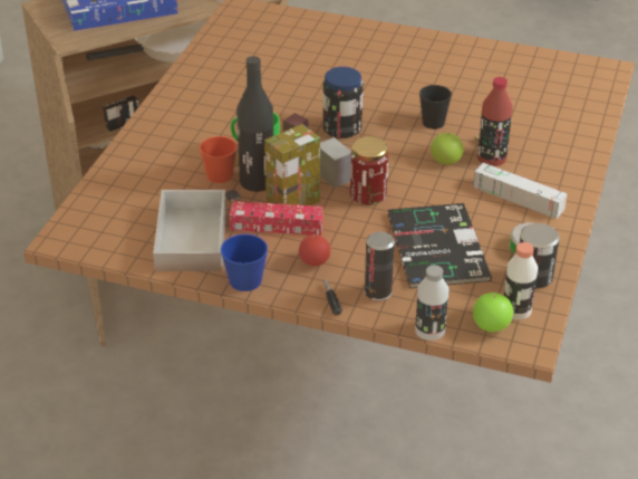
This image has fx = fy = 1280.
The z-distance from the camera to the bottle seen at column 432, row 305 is 2.31 m.
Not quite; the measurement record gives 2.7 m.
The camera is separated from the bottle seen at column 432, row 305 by 2.7 m.
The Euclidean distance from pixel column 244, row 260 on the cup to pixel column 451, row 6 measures 3.32 m.
